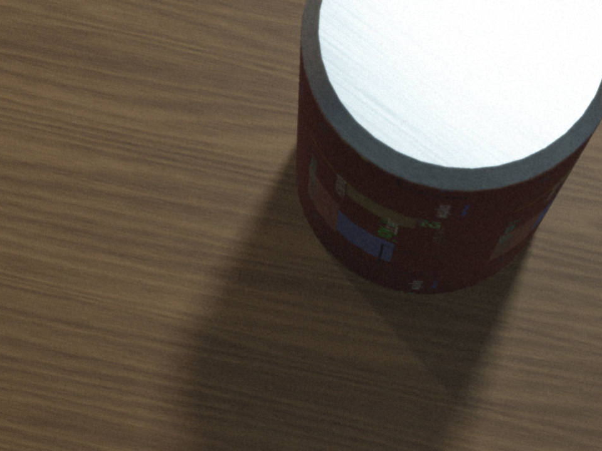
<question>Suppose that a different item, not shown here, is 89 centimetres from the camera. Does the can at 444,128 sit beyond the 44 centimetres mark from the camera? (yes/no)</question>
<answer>No</answer>
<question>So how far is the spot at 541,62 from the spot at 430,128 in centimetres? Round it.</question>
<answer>3</answer>
